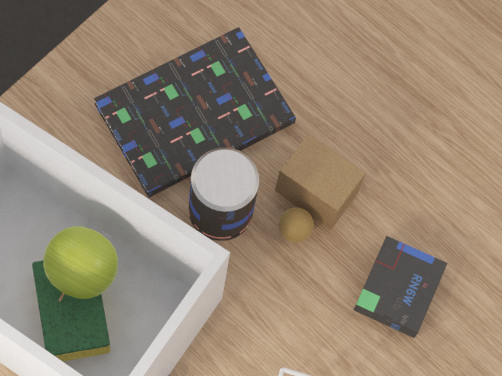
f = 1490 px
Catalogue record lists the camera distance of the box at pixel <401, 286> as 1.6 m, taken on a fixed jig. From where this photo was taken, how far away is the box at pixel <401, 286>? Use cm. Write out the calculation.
Depth ≈ 160.0 cm (from the question)
There's nothing to calculate: the depth is 160.0 cm.
